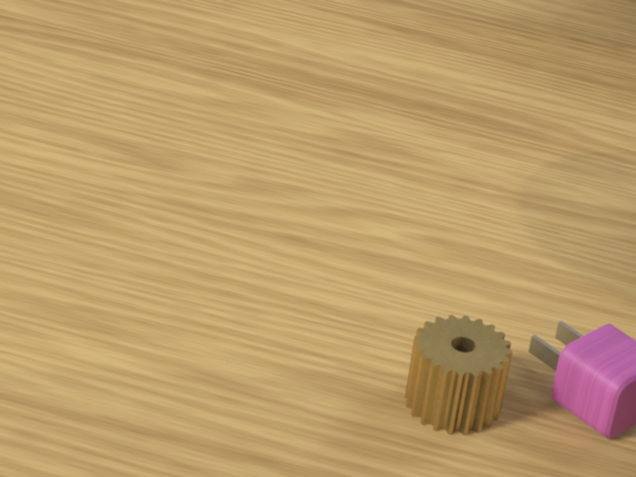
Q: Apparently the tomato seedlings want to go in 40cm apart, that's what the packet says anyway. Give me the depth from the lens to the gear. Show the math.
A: Physical span ≈ 2.9 cm
Edges: (410, 365), (506, 384)
Span in pixels = √((506 − 410)² + (384 − 365)²) = 98 px
Focal length ≈ 1600 px
Depth = focal length × physical span ÷ span in pixels = 1600 × 2.9 ÷ 98 = 47.3 cm
